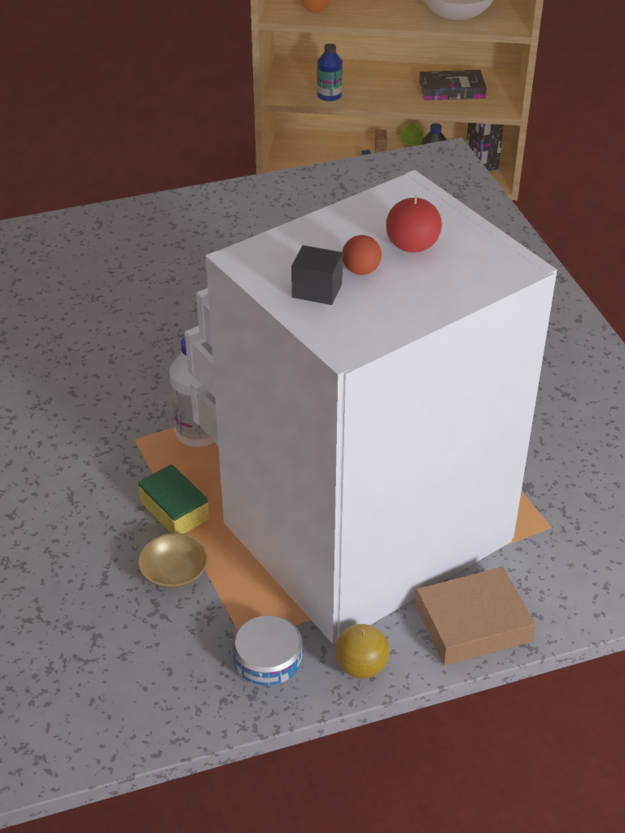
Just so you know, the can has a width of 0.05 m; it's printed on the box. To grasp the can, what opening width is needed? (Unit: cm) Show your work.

Actual span ≈ 5.0 cm (your figure)
Answer: 5.0 cm
